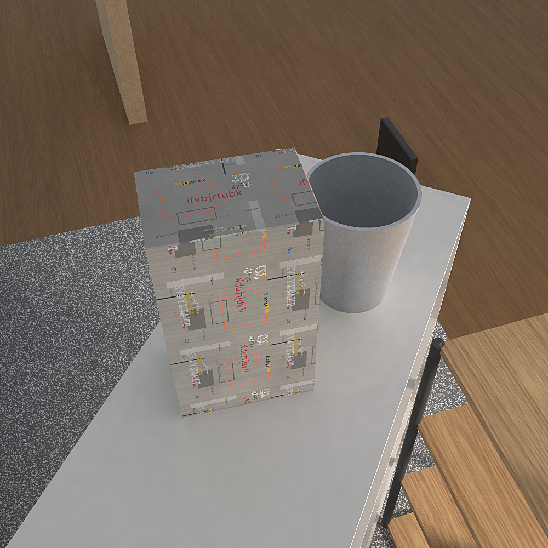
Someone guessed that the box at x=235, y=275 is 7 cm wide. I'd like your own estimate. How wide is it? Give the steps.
Depth ≈ 38.1 cm
Edge pixels: (155, 295), (321, 269)
Size in pixels = √((321 − 155)² + (295 − 269)²) = 168 px
Focal length ≈ 670 px
Real size = depth × size in pixels / focal length = 38.1 × 168 / 670 = 9.6 cm
